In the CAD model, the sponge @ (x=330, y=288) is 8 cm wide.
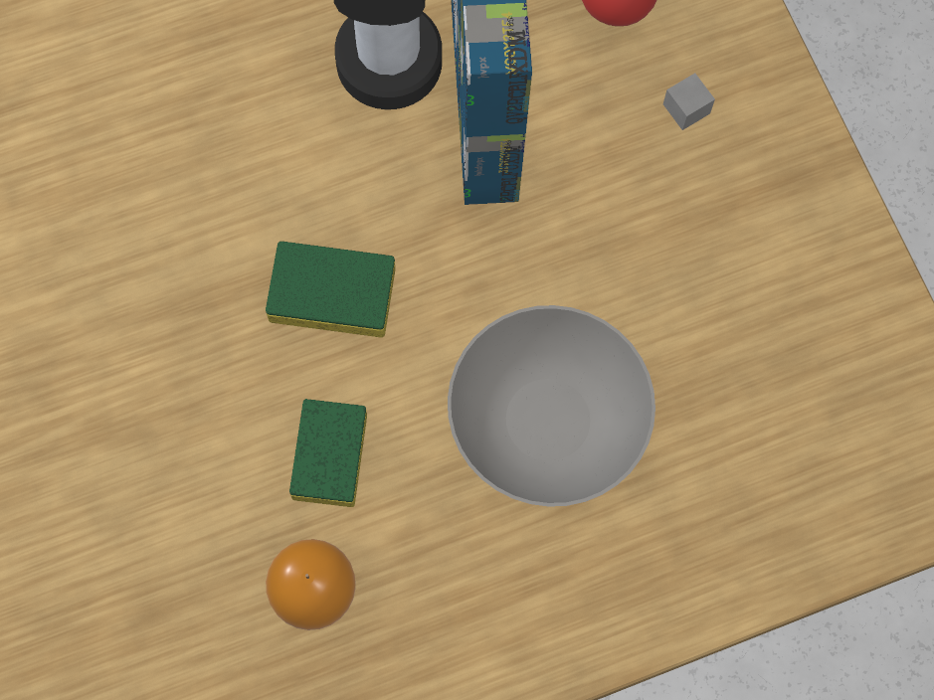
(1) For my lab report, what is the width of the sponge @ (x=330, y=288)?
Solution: 8 cm
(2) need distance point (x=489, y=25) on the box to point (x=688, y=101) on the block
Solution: 34 cm
